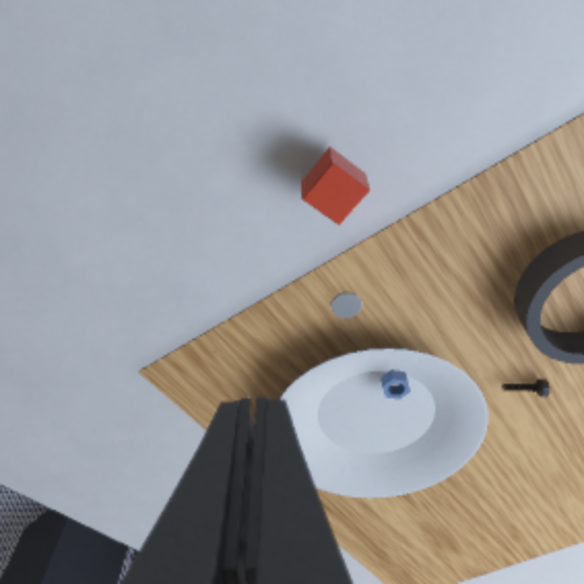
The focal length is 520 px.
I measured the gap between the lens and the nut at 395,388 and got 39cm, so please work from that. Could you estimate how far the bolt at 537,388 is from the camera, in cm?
About 38.8cm

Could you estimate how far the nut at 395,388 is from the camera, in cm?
39cm

